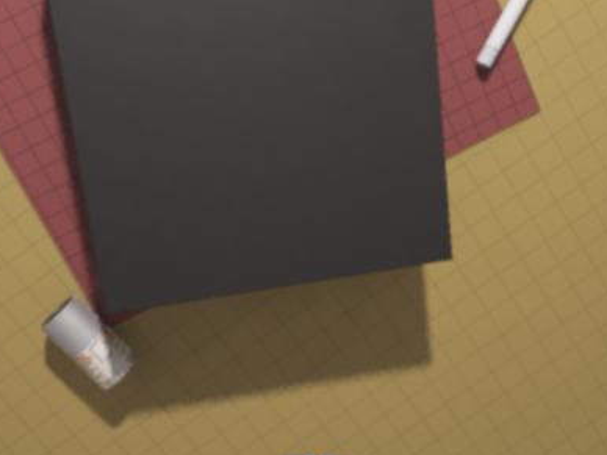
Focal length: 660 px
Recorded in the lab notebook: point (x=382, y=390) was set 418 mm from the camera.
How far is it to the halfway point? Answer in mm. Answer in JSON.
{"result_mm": 209}

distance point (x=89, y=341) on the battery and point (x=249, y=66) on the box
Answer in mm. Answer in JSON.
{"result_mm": 171}

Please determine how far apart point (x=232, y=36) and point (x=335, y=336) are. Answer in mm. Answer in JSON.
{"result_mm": 193}

